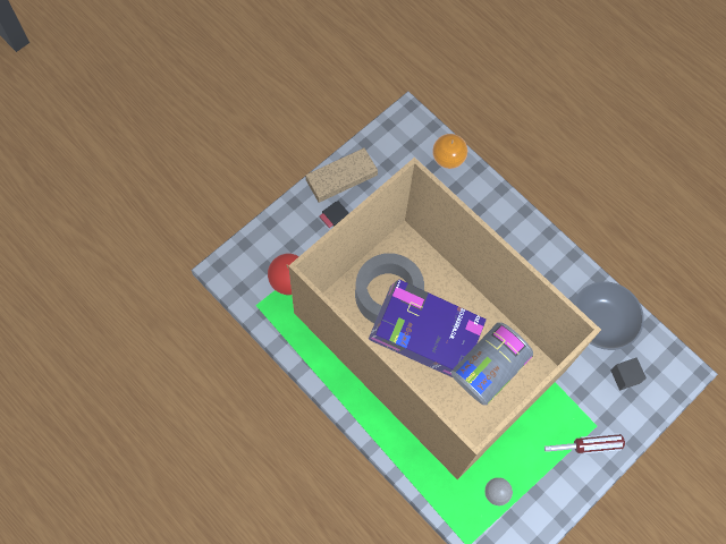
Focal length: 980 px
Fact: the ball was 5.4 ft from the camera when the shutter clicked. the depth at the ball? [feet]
5.4 ft.
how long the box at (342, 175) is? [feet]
0.4 ft.
